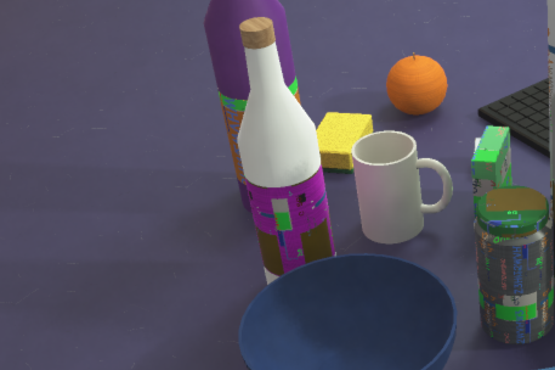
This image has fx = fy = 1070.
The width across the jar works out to 67 millimeters.
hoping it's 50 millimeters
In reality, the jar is 67 millimeters wide.
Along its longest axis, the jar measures 150 millimeters.
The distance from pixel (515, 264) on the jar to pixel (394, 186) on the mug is 218 millimeters.
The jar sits 957 millimeters from the camera.
